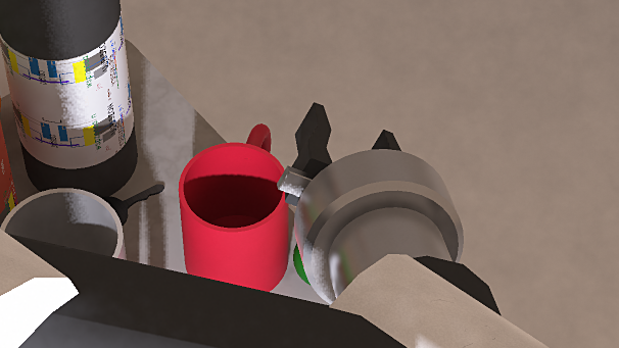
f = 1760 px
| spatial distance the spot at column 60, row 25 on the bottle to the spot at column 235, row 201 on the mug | 18.9 centimetres |
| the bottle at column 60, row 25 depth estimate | 102.3 centimetres |
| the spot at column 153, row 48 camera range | 230 centimetres |
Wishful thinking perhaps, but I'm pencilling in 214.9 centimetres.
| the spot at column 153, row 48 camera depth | 230 centimetres |
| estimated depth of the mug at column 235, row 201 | 114.8 centimetres |
